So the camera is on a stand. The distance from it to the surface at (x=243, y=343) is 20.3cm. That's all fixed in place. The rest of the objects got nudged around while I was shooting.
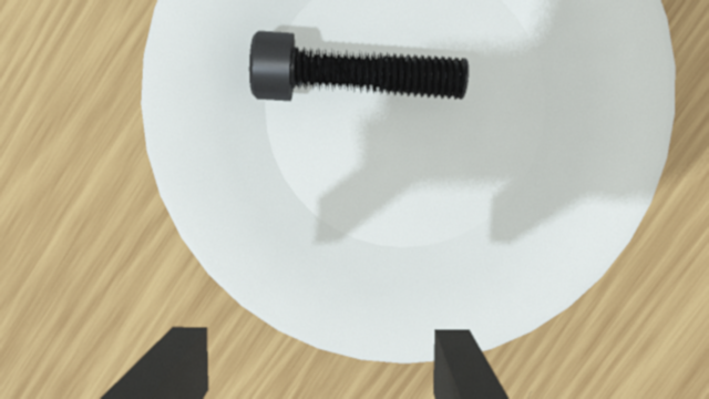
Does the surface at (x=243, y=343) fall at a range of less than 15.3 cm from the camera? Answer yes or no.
No.
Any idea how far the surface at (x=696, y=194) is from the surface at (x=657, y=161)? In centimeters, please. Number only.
3.4
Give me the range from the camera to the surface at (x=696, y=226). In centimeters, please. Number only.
20.2
